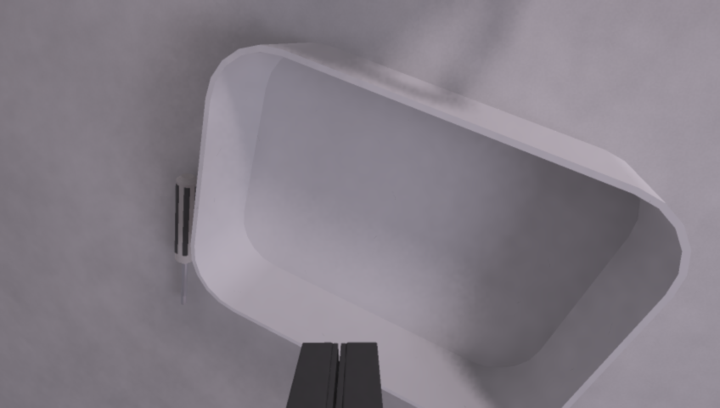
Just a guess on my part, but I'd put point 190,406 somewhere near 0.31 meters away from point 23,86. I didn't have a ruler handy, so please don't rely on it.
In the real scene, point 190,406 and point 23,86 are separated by 0.315 meters, point to point.
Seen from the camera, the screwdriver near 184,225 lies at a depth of 0.267 meters.
